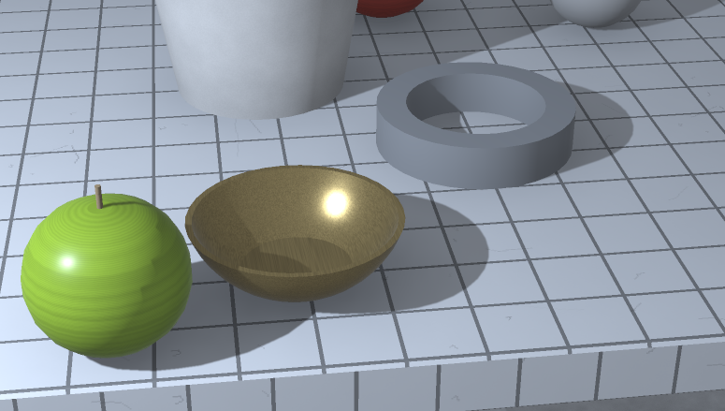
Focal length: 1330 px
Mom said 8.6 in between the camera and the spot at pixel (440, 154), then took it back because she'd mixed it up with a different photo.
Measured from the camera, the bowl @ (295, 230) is 25.4 in away.
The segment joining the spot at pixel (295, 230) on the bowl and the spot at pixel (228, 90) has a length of 5.5 in.
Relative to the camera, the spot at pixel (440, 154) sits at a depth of 27.1 in.
